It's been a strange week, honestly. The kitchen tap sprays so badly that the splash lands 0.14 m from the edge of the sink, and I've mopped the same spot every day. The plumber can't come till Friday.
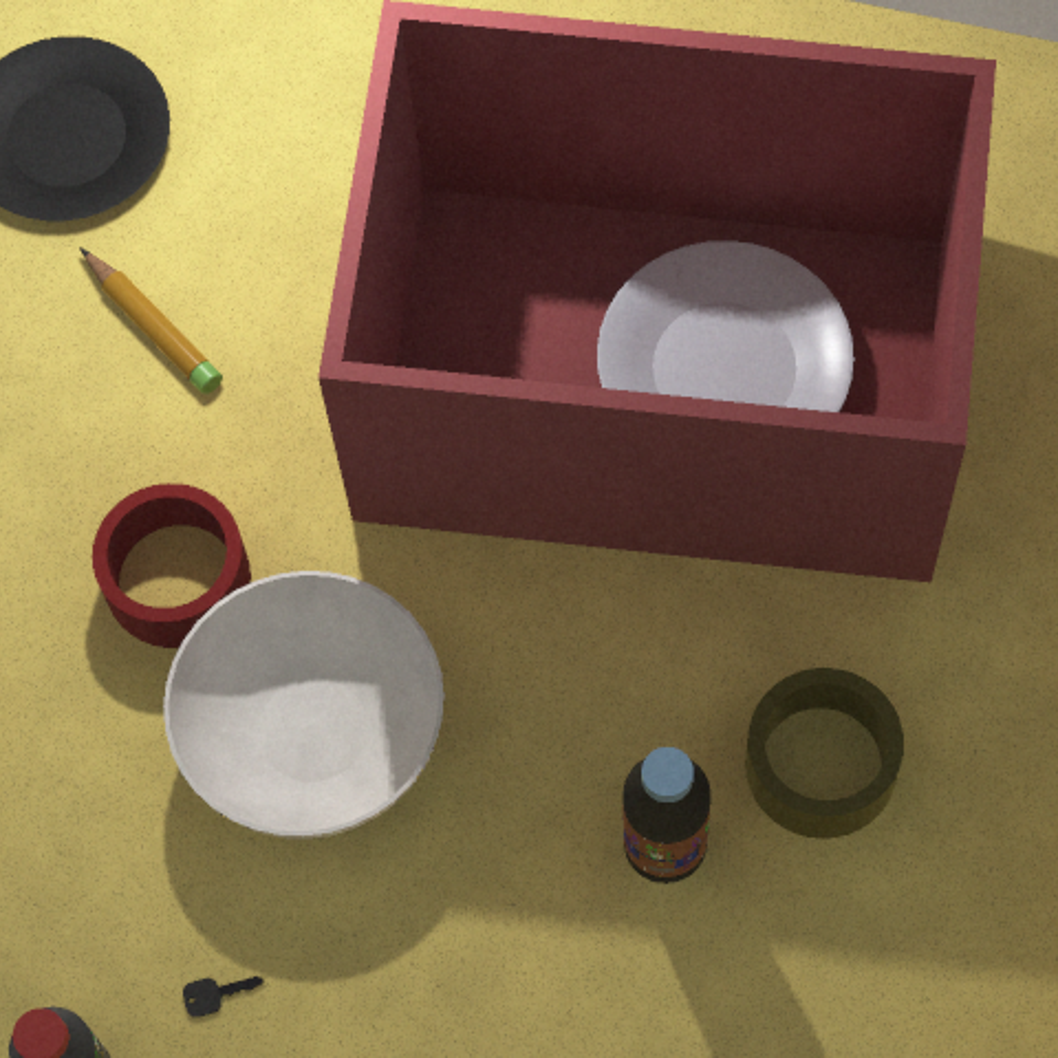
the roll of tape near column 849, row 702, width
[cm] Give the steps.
Distance ≈ 180.7 cm
Endpoints: (747, 734), (897, 771)
Span in the image = √((897 − 747)² + (771 − 734)²) = 154 px
Focal length ≈ 2930 px
Physical span = distance × span in the image / focal length = 180.7 × 154 / 2930 = 9.5 cm
